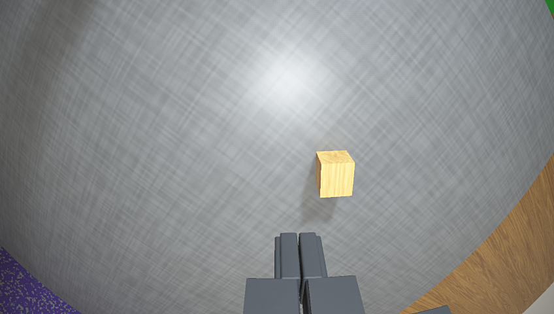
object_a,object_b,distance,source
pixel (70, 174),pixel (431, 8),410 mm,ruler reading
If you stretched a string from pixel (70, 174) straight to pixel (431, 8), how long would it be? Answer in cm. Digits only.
41
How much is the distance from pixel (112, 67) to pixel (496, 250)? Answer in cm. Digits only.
210.6
